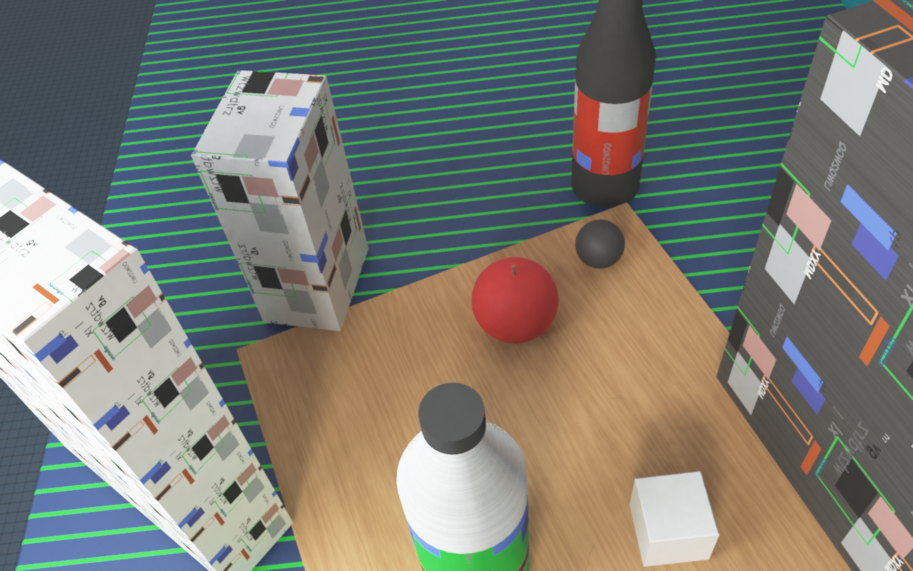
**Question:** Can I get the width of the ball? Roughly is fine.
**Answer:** 4 cm

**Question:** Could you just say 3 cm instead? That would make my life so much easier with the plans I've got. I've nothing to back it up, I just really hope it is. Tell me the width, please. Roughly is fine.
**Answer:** 4 cm

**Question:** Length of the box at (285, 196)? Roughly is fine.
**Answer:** 20 cm

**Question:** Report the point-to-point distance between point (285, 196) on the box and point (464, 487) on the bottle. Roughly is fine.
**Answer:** 25 cm

